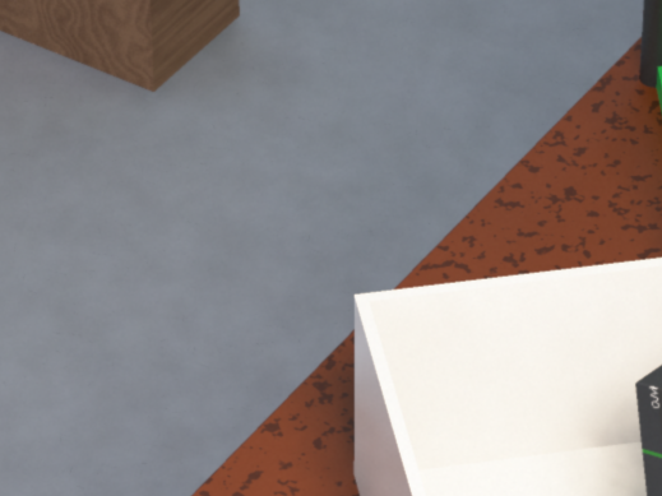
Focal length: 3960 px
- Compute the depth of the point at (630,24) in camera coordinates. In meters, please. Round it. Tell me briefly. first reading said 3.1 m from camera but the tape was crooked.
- Around 3.8 m.
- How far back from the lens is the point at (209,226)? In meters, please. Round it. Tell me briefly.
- Roughly 3.6 m from the viewpoint.
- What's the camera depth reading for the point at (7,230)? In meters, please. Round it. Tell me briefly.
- About 3.6 m from the camera.
